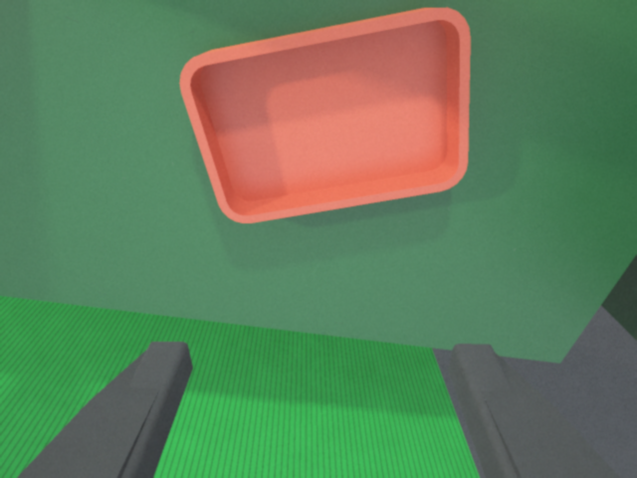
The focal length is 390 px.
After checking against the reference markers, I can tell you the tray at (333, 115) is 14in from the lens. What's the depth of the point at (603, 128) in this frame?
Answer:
14.6in from the camera.
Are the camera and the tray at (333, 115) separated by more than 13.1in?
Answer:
yes
